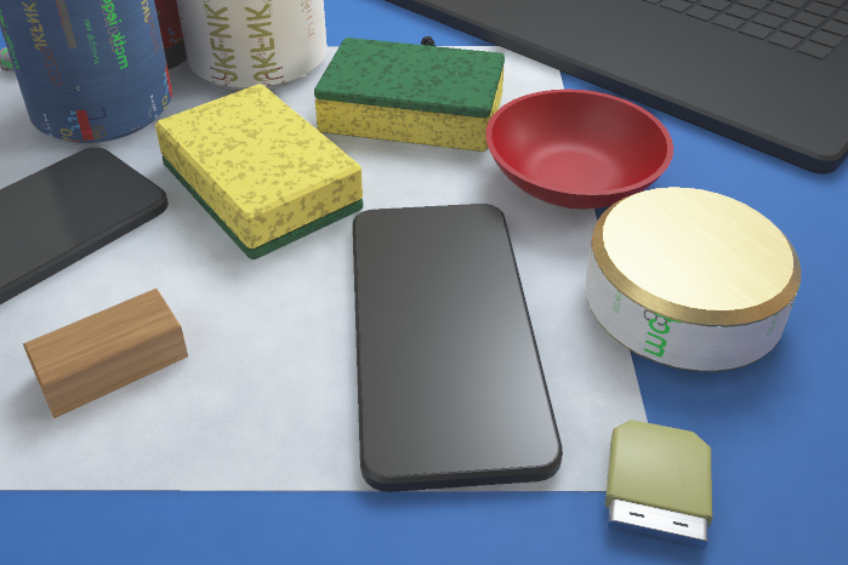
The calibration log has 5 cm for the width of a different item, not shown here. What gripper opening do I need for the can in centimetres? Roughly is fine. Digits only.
8
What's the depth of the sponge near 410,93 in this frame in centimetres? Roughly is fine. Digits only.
48
